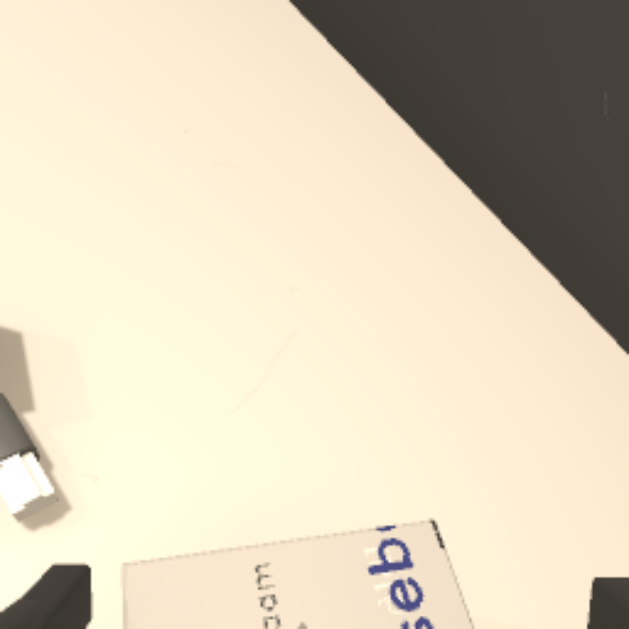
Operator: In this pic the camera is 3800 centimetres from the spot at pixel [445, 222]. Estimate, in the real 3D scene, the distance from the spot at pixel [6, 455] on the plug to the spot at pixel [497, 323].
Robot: 19.6 centimetres
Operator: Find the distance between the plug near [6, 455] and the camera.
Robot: 13.4 centimetres
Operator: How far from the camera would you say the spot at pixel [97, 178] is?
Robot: 24.1 centimetres
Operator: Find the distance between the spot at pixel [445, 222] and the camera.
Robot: That 3800 centimetres doesn't fit this picture. I'd estimate 27.8 centimetres.
